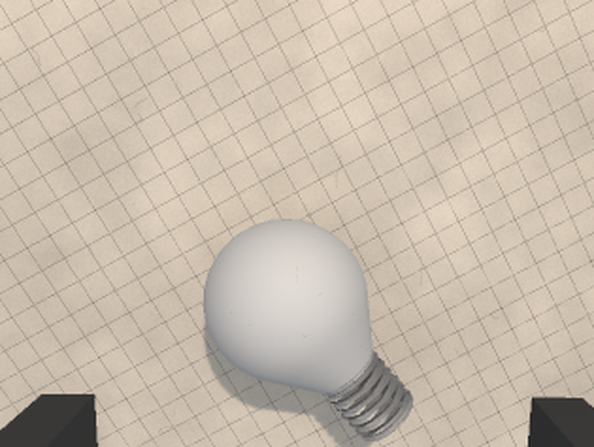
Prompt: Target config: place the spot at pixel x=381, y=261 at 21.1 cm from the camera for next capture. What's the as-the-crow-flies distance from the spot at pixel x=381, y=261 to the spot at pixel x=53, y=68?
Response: Roughly 14.7 cm.

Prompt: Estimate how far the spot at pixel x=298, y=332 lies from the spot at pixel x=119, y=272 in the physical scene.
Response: Roughly 9.4 cm.

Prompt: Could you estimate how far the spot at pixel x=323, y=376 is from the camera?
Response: Roughly 20 cm.

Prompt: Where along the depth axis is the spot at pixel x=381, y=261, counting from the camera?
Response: Roughly 24.4 cm.

